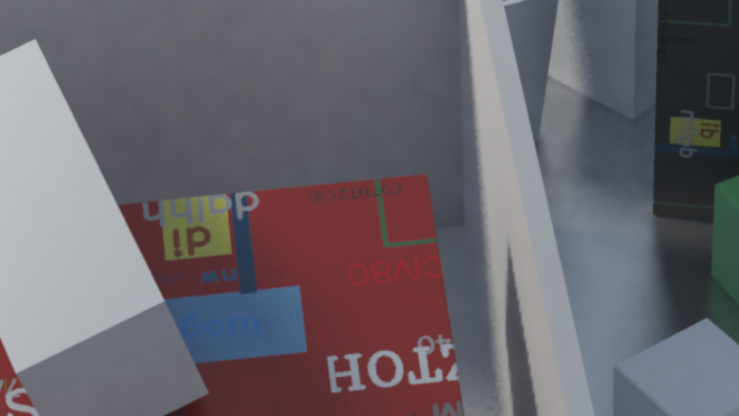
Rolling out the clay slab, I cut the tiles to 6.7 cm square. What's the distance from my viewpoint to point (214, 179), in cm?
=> 135.5 cm
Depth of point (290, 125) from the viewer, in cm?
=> 134.1 cm
